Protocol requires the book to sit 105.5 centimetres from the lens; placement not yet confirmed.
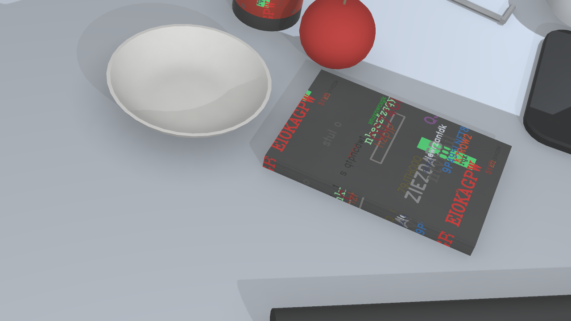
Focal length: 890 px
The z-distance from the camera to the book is 72.4 centimetres.
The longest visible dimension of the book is 17.8 centimetres.
